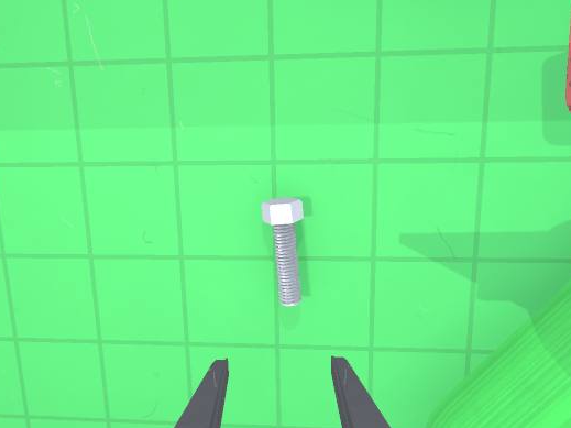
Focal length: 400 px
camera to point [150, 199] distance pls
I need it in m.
around 0.222 metres
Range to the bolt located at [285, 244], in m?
around 0.209 metres
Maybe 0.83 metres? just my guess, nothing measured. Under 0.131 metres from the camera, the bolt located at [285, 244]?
no
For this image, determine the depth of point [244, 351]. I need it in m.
around 0.24 metres
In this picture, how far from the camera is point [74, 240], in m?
around 0.231 metres
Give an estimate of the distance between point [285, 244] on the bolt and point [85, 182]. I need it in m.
around 0.118 metres
